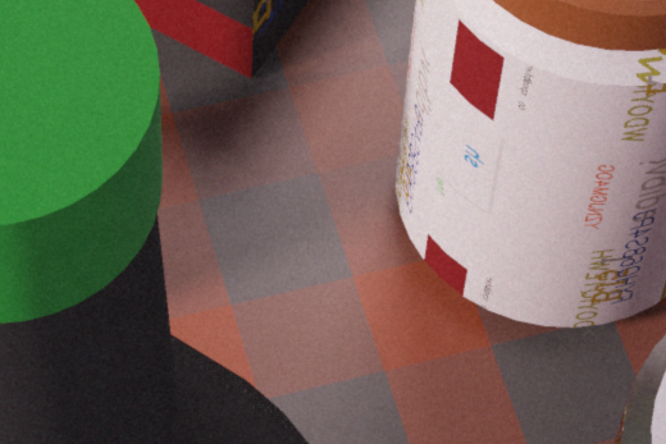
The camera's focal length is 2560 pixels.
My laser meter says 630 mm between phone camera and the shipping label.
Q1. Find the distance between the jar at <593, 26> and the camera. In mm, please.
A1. Estimated at 456 mm.

